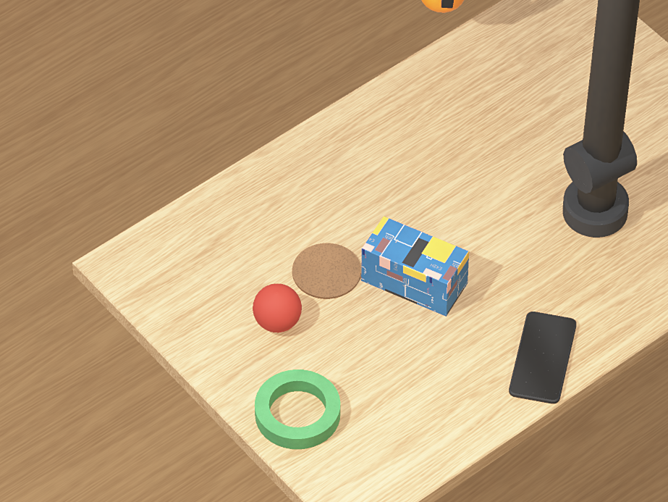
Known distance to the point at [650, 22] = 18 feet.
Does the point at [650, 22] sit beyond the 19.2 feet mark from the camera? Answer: nope
